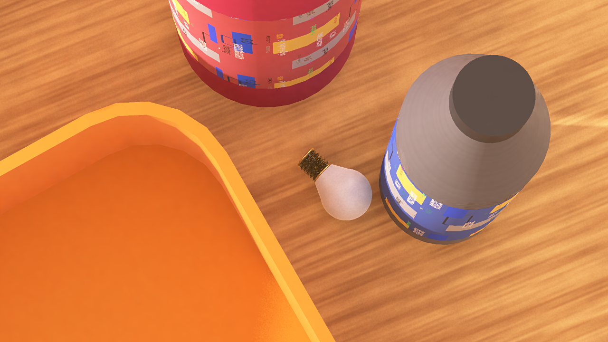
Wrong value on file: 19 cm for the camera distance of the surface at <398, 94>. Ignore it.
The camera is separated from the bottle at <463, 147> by 58 cm.
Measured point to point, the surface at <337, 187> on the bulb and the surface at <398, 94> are 6.3 cm apart.
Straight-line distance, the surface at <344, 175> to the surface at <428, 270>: 6.2 cm.
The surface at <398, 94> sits 74.9 cm from the camera.
